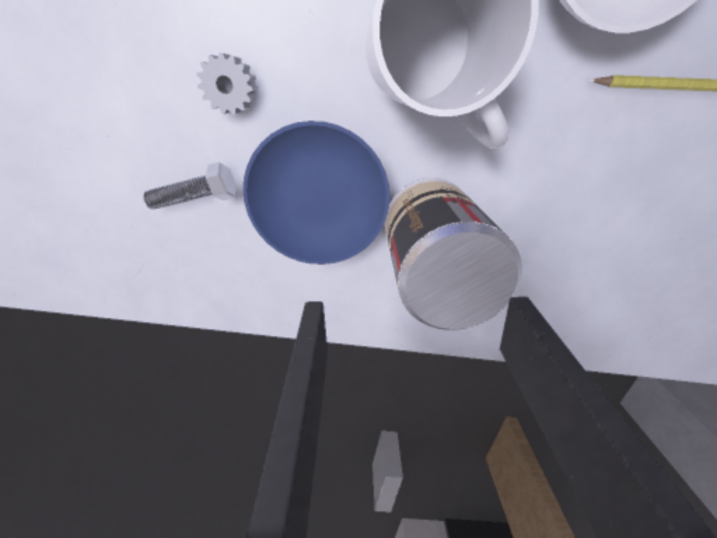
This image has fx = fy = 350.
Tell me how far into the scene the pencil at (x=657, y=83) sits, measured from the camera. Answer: about 25.1 cm
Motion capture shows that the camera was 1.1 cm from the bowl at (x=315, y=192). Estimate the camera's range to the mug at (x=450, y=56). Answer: about 24.4 cm
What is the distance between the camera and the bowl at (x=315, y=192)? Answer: I think there's been a mix-up: it looks like 28.8 cm, not 1.1 cm.
